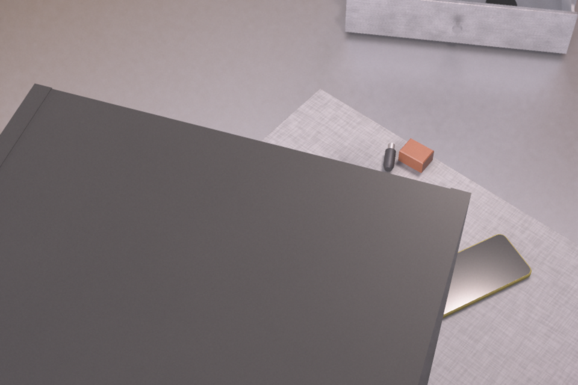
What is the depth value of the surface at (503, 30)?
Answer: 268.1 cm
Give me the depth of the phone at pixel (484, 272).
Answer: 132.2 cm
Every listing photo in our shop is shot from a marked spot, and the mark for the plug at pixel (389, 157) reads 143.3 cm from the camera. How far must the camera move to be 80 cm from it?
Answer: 63.3 cm
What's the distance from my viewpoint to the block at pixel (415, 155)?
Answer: 142.5 cm
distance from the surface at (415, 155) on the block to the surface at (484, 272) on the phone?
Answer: 21 cm
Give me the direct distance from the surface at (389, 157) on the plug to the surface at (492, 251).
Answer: 20.9 cm
